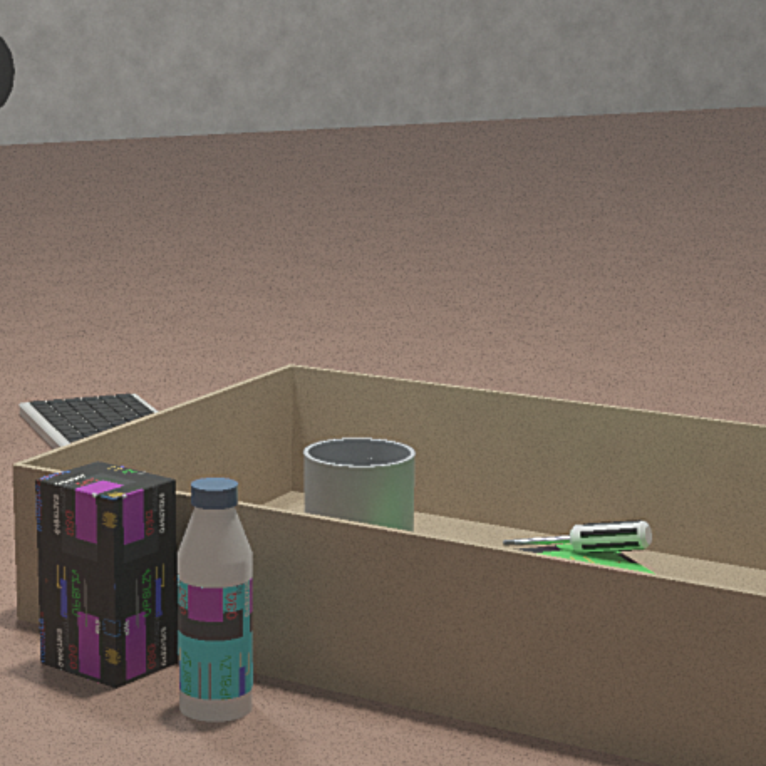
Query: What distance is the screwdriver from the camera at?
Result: 1.49 metres.
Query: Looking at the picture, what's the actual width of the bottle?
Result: 0.05 metres.
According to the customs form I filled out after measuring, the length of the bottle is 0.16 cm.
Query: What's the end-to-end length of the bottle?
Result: That 0.16 cm doesn't fit this picture. I'd estimate 0.16 metres.
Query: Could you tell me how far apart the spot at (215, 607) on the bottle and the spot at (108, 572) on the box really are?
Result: 0.09 metres.
